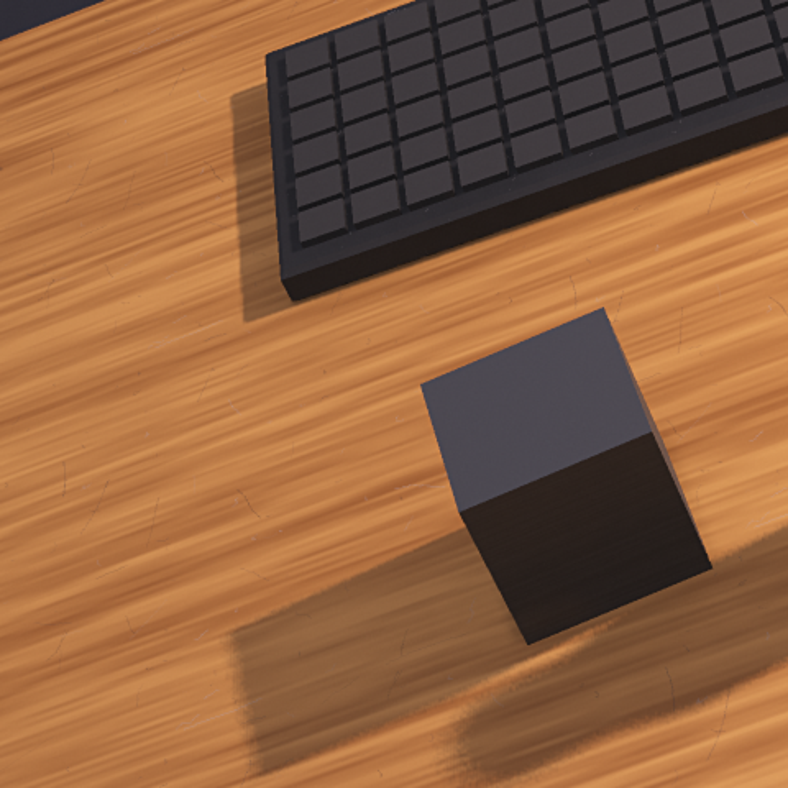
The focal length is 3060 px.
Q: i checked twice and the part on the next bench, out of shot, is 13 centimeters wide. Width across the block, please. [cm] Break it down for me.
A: Depth ≈ 83.5 cm
Edges: (463, 519), (660, 436)
Span in pixels = √((660 − 463)² + (519 − 436)²) = 214 px
Physical span = depth × span in pixels / focal length = 83.5 × 214 / 3060 = 5.8 cm
